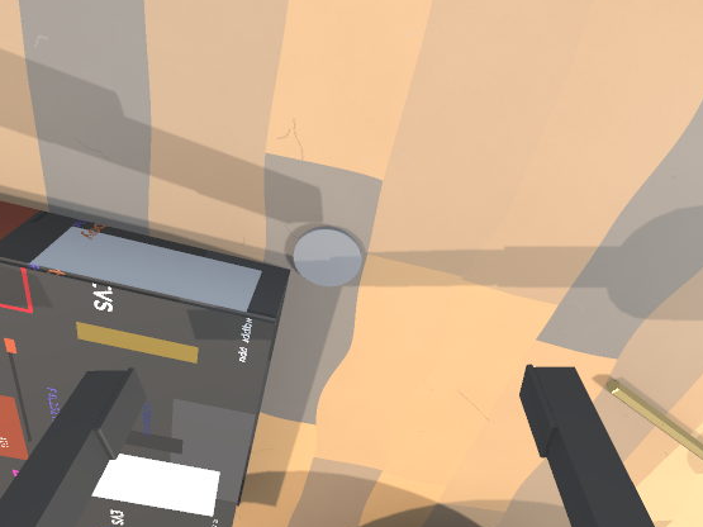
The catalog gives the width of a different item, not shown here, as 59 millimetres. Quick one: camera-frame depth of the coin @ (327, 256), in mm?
Around 136 millimetres
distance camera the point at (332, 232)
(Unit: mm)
Around 131 millimetres
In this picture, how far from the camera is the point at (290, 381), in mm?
Around 169 millimetres
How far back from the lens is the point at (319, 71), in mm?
Around 109 millimetres
